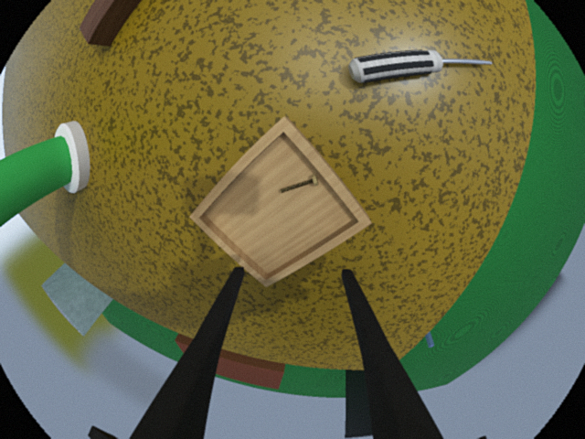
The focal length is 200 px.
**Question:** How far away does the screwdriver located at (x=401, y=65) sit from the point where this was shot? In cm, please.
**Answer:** 7.5

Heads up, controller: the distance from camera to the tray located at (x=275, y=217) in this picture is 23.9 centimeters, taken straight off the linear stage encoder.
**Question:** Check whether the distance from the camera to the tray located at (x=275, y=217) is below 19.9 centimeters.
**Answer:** No

